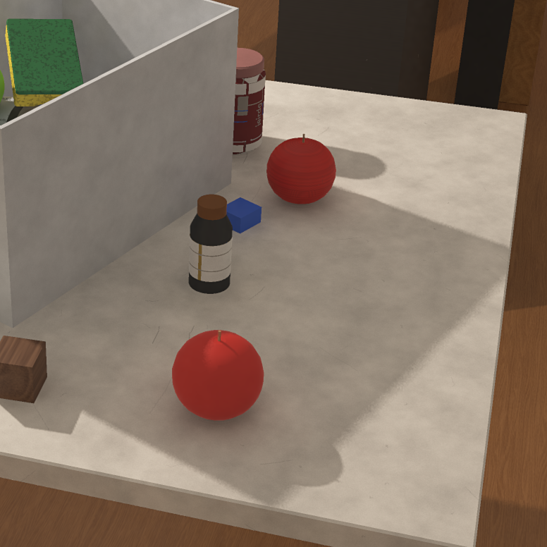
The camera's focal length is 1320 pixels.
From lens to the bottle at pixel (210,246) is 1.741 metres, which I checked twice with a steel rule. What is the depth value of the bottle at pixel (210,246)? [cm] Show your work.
Distance = 174.1 cm (given)
So the depth is 174.1 cm.
